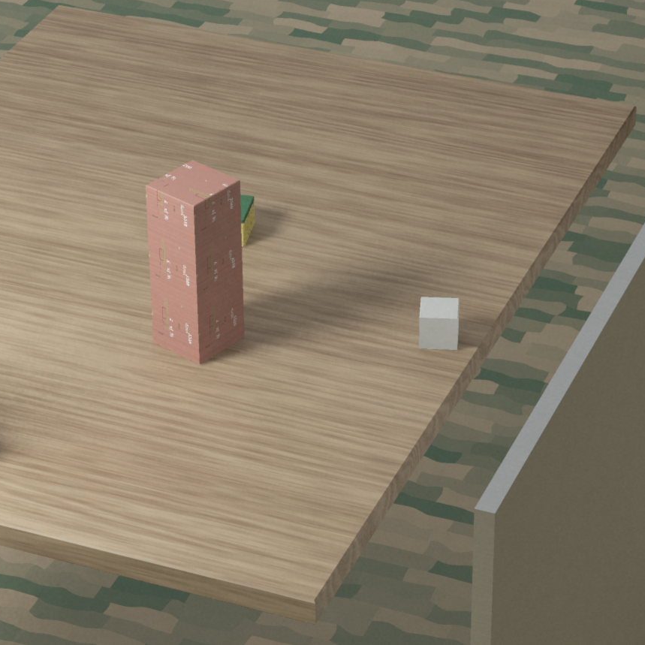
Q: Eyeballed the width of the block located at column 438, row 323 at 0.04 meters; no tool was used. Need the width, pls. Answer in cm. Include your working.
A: Depth ~ 298.4 cm
Edge pixels: (420, 322), (458, 324)
Size in the image = sqrt((458 - 420)**2 + (324 - 322)**2) = 38 px
Focal length ~ 2710 px
Real size = depth * size in the image / focal length = 298.4 * 38 / 2710 = 4.2 cm
